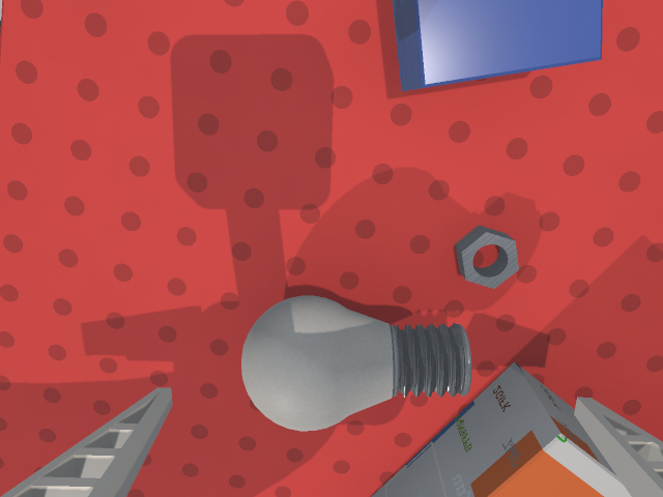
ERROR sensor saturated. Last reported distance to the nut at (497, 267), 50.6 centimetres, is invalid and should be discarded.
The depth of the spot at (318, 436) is 20.8 centimetres.
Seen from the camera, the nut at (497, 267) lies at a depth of 17.7 centimetres.
